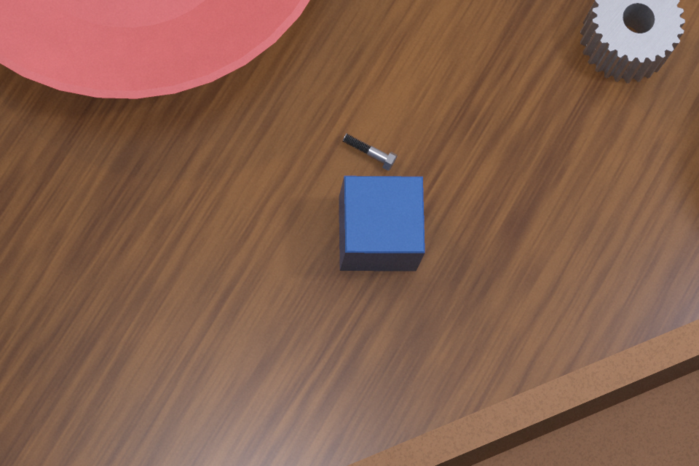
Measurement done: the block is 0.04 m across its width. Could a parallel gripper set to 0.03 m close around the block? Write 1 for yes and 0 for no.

0

